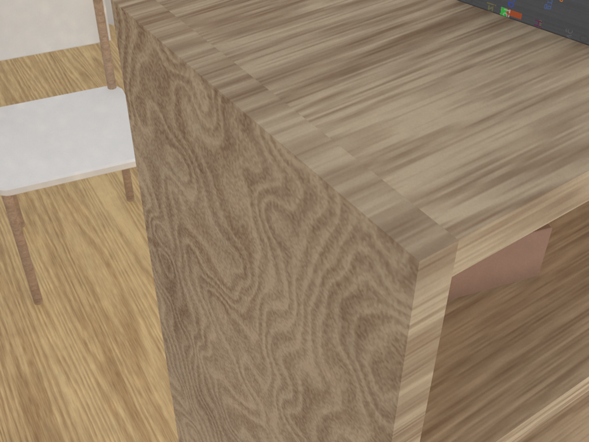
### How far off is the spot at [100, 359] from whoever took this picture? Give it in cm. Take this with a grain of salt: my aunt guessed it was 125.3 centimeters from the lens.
229.3 centimeters

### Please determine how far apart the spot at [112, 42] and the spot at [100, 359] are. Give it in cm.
186.9 centimeters

